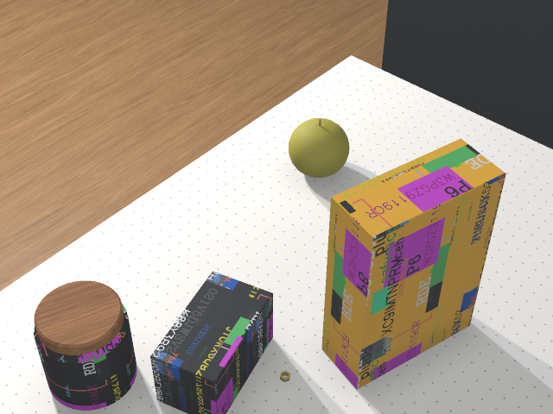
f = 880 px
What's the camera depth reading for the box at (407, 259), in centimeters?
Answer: That's 77.8 centimeters.
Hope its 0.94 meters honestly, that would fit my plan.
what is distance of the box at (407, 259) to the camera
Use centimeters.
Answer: 77.8 centimeters.
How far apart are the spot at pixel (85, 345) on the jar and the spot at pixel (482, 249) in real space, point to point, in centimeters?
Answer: Roughly 38.5 centimeters.
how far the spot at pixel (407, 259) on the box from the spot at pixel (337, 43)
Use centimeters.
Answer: About 184.4 centimeters.
